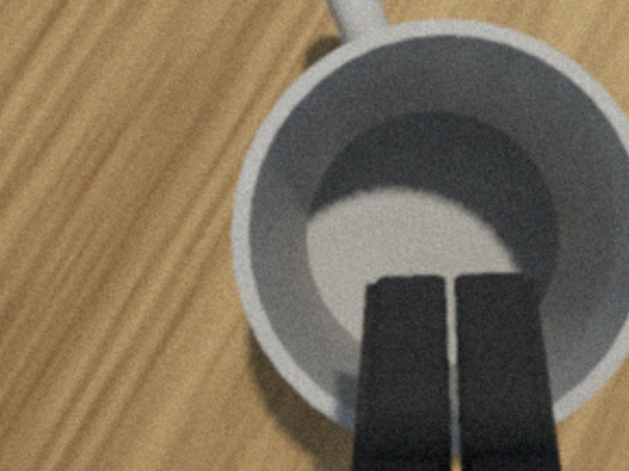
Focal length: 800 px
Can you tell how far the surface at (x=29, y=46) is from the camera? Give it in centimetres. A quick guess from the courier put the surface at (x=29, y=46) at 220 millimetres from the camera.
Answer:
24.7
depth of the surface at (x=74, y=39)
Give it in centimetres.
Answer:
24.6
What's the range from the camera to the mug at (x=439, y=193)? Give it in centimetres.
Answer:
22.8
